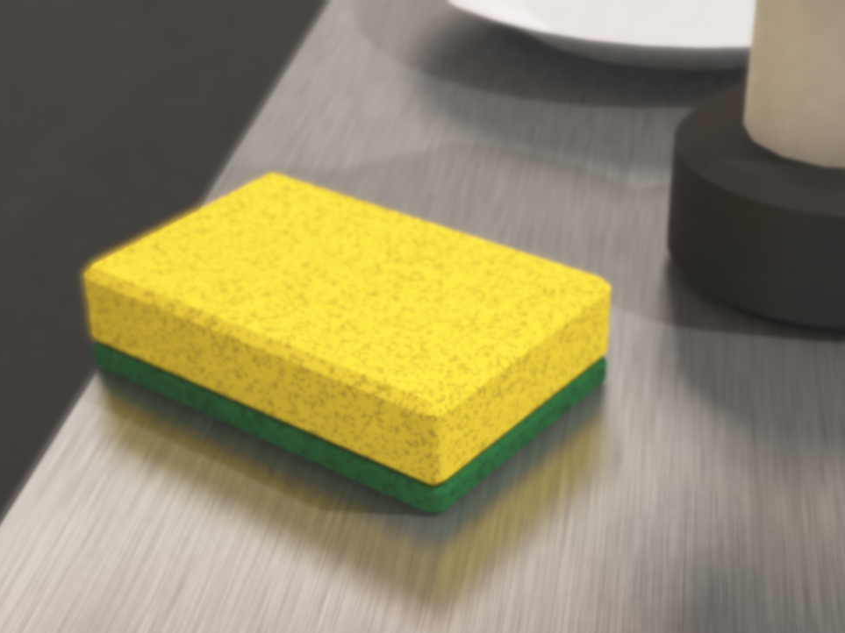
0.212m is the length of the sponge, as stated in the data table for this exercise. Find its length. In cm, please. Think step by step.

Real size = 21.2 cm (from the question)
Answer: 21.2 cm
